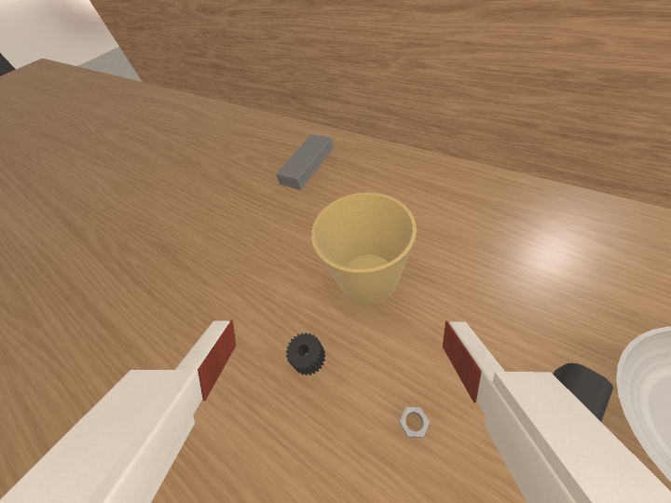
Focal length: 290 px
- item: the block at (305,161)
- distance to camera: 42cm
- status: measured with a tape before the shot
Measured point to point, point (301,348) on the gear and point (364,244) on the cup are 12.6cm apart.
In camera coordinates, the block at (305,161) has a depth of 42cm.
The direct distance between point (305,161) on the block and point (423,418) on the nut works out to 34.5cm.
